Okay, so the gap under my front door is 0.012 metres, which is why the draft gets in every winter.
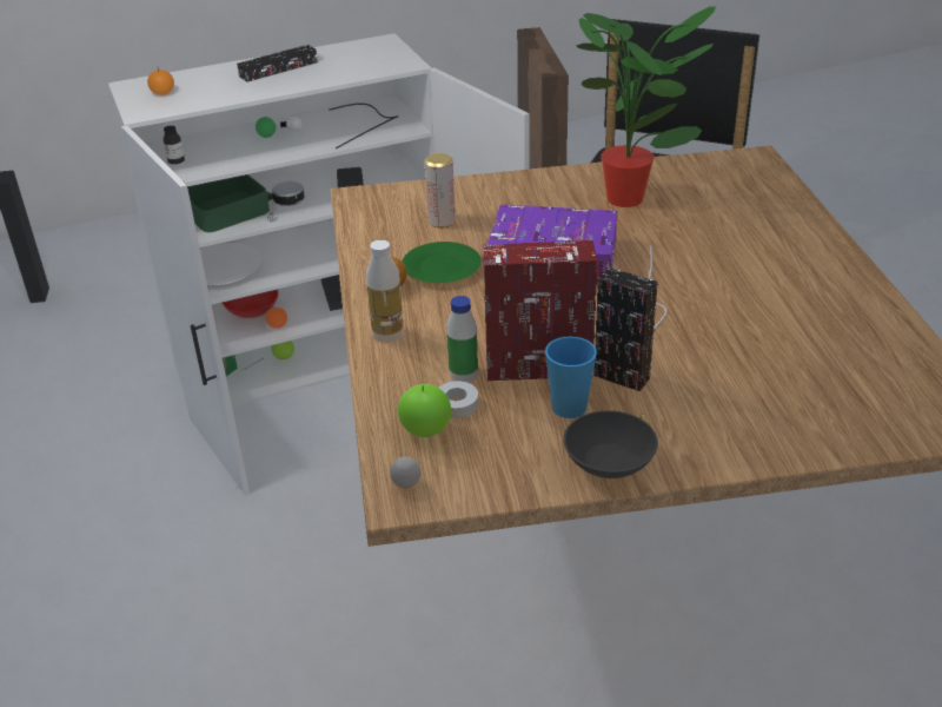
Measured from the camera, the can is 2 metres away.
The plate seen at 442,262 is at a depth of 2 metres.
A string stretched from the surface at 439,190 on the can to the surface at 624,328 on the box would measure 0.6 metres.
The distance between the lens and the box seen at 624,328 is 1.6 metres.
